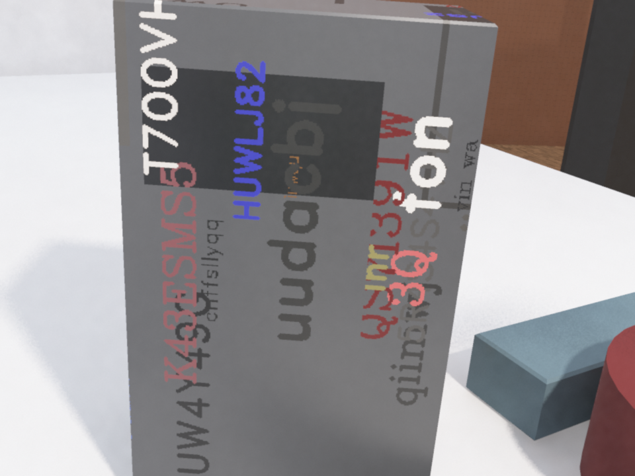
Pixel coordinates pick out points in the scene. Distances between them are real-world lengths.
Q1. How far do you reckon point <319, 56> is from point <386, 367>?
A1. 3.7 inches

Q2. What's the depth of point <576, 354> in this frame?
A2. 11.7 inches

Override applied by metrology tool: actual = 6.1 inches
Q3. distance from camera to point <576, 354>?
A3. 6.1 inches

